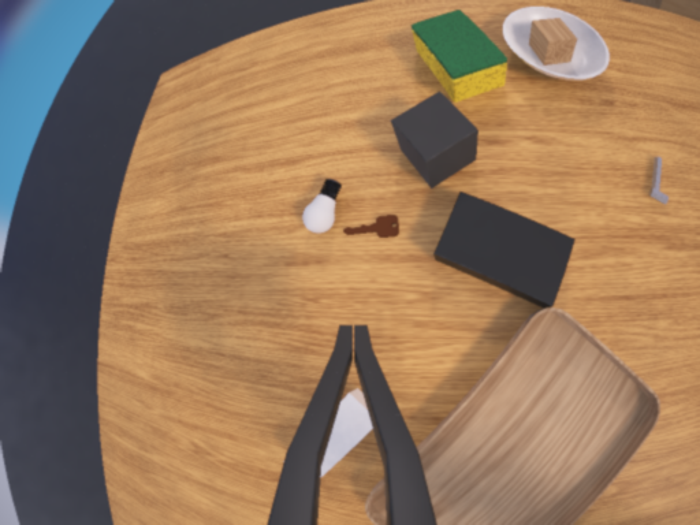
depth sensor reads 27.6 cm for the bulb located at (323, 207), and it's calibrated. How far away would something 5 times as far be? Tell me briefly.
That would be 138 cm.
